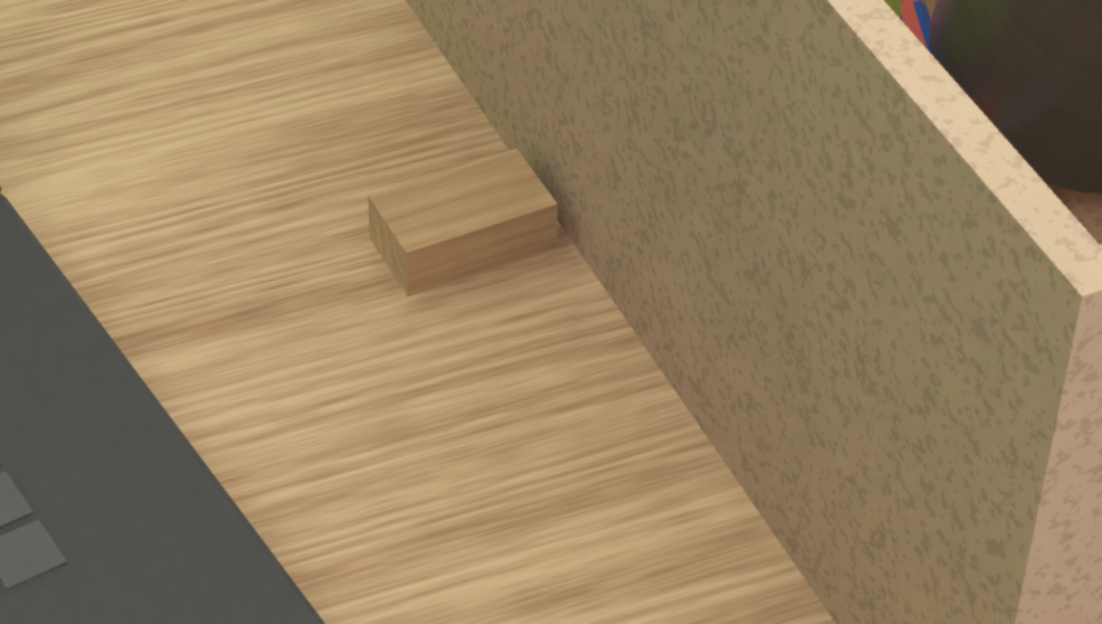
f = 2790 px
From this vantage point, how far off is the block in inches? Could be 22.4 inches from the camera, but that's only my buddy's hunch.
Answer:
30.1 inches
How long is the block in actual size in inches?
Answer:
2 inches
